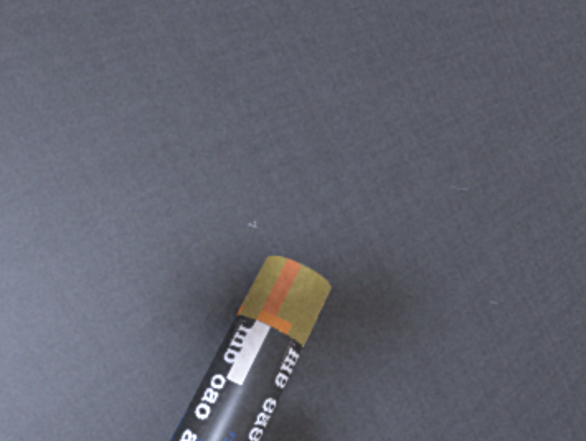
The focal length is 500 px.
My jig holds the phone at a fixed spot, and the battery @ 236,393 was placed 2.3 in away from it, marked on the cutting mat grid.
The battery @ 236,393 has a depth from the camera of 2.3 in.
